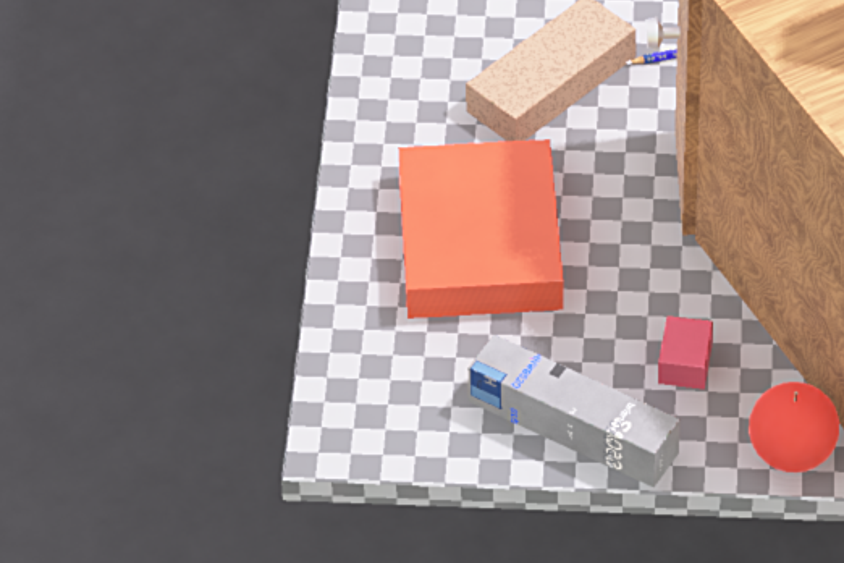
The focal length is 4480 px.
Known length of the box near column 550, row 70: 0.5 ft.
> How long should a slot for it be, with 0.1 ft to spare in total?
Going by the figure you gave, it's 0.6 ft.
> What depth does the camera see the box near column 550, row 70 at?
12.2 ft from the camera.
